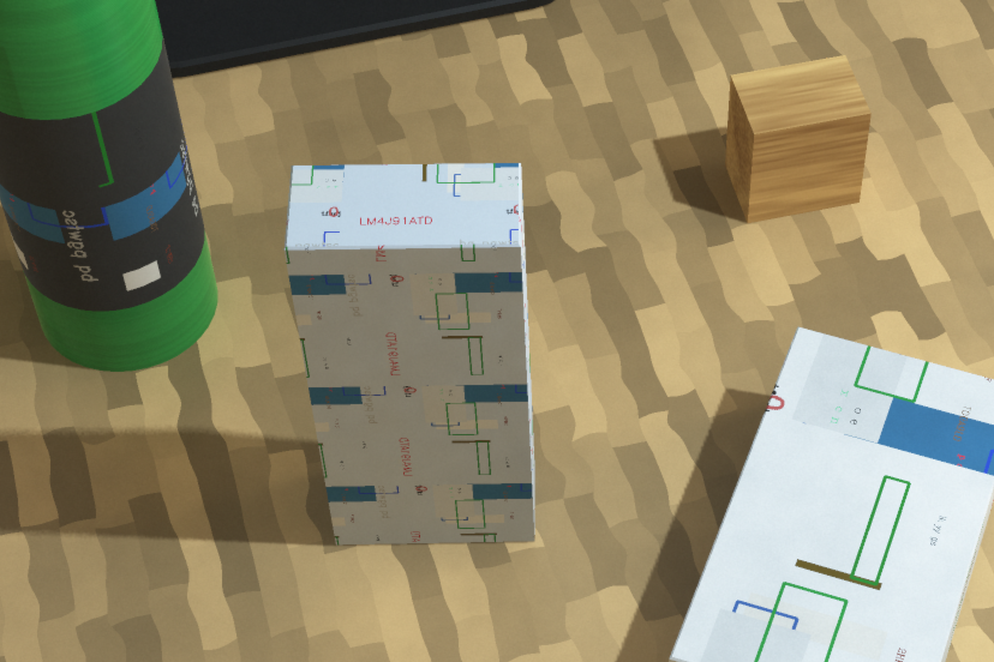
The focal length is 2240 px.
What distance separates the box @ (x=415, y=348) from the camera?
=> 792 millimetres.
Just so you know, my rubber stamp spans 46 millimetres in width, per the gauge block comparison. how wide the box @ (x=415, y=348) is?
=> 80 millimetres.
